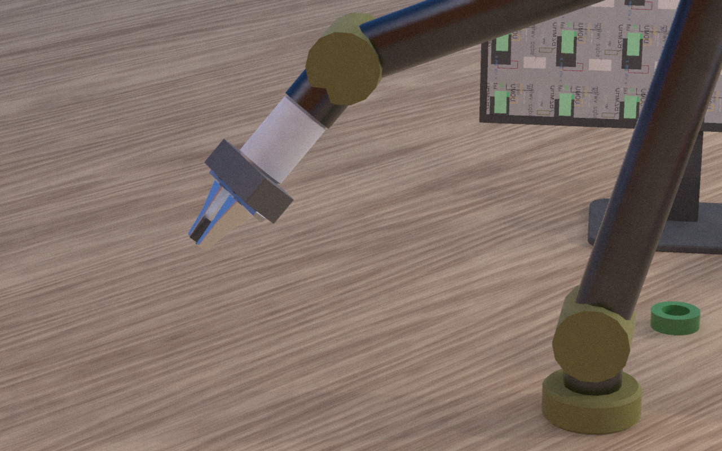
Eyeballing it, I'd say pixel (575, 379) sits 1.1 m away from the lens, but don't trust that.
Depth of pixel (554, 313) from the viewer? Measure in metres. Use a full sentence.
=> Along the camera's viewing axis, pixel (554, 313) is 2.35 m out.
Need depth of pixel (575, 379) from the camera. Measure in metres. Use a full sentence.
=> The distance between the lens and pixel (575, 379) is 2.06 m.
